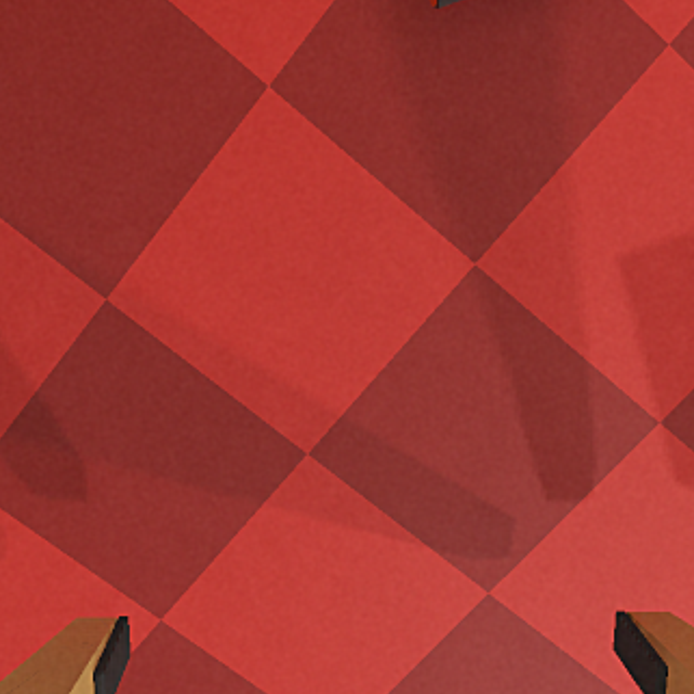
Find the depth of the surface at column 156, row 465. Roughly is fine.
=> I'd estimate 14 cm.
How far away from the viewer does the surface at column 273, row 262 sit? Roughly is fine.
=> 14 cm or so.
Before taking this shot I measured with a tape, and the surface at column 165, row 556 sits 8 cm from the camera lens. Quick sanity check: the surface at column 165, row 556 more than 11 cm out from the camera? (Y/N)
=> N
